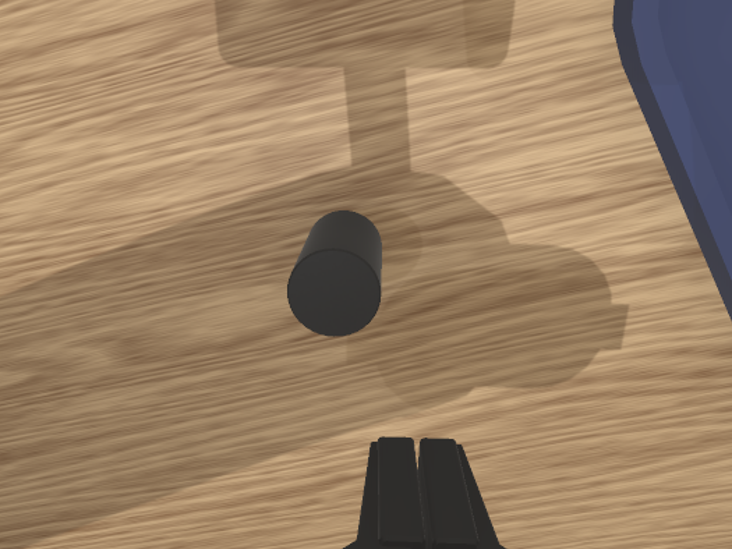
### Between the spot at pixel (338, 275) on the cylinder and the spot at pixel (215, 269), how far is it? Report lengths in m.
0.055

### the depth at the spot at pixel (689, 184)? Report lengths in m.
0.151

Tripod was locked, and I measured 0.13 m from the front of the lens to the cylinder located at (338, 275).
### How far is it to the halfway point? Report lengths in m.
0.065

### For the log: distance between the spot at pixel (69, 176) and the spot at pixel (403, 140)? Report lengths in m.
0.09

